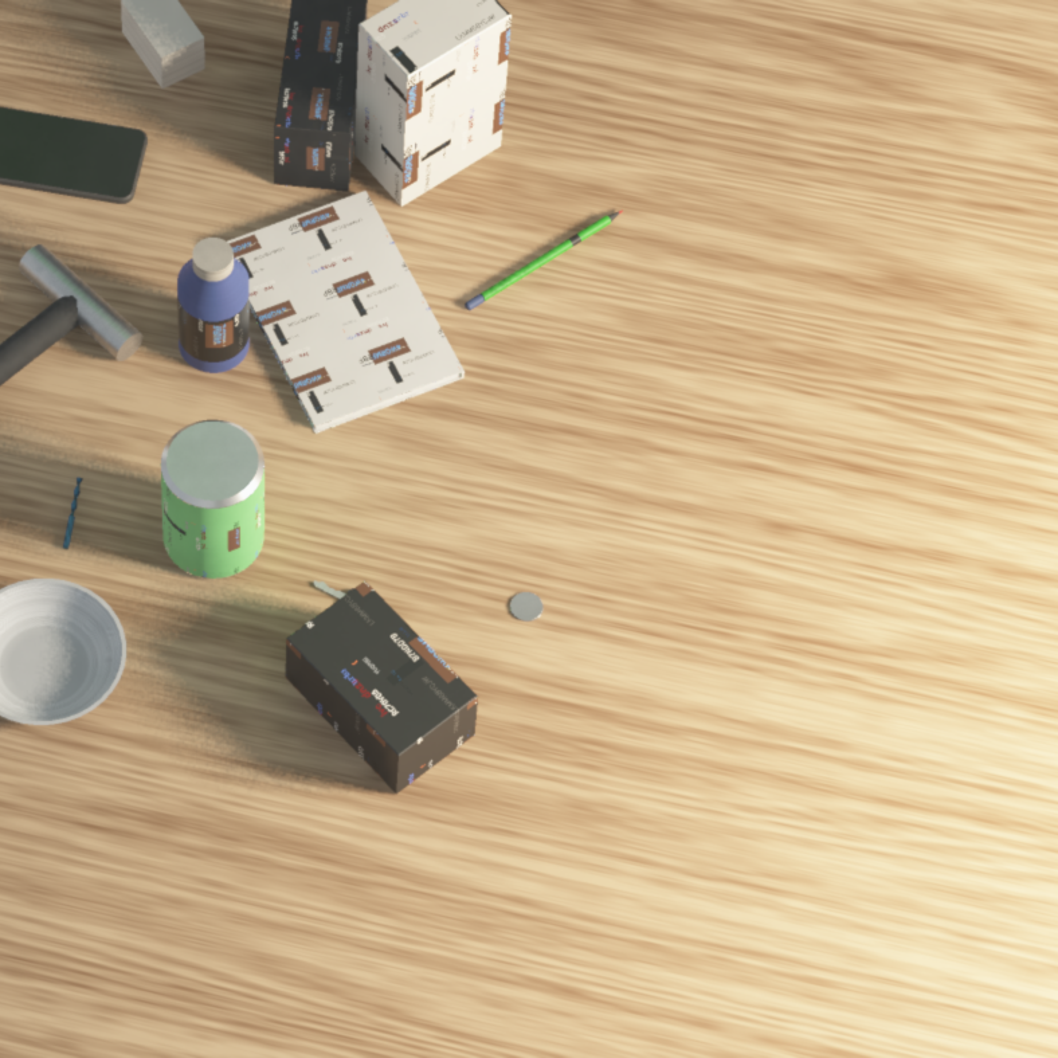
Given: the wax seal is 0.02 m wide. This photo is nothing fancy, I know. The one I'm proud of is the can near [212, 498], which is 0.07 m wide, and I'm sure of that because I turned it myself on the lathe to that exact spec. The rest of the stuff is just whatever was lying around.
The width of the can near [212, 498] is 0.07 m.
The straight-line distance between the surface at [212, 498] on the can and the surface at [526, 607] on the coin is 0.25 m.
